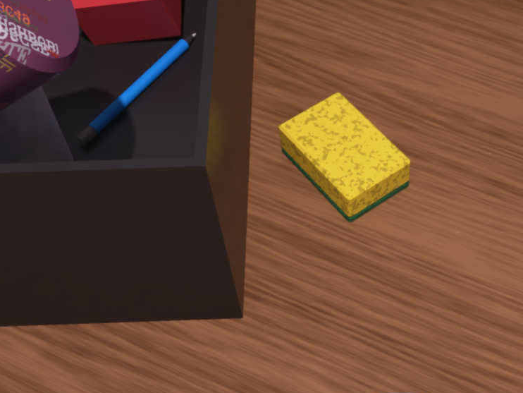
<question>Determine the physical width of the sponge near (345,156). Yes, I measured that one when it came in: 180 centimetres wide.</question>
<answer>I think there's been a mix-up: it looks like 6.5 centimetres, not 180 centimetres.</answer>
